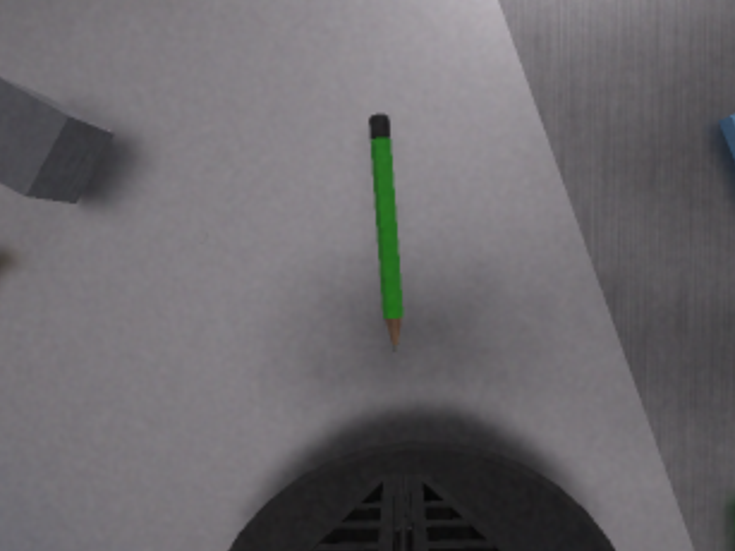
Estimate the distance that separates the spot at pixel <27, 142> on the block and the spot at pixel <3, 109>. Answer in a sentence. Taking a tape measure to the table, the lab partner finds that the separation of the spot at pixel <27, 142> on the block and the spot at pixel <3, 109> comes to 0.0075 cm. It looks closer to 1.4 cm, so I'd double-check that 0.0075 cm.
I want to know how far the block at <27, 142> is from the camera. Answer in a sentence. Its depth is about 22.7 cm.
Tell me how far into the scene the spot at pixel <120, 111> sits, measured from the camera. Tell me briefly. Maybe 25.8 cm.
